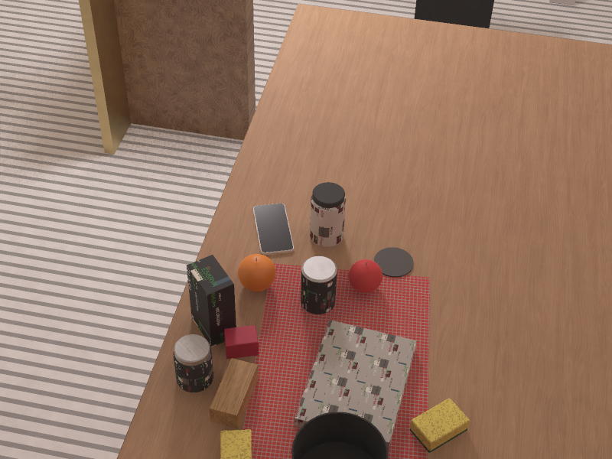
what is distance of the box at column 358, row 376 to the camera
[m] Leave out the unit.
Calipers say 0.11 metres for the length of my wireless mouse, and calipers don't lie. 1.86
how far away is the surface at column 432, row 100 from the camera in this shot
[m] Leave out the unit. 2.54
